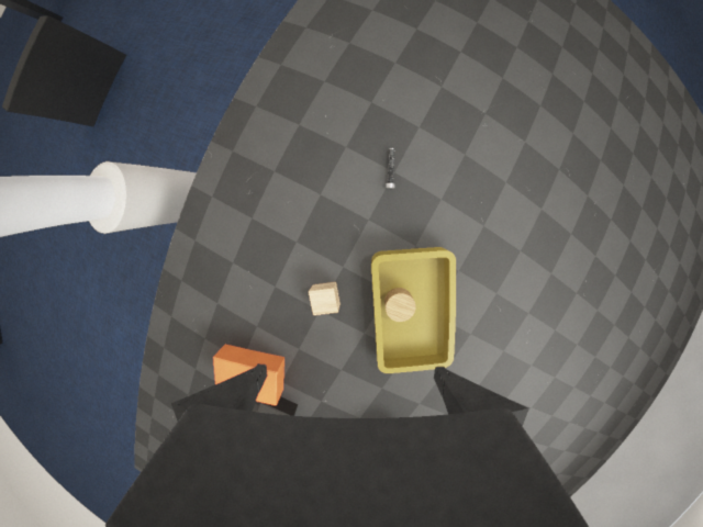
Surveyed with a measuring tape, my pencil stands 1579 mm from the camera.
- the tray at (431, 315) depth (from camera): 299 mm
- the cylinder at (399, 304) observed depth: 277 mm
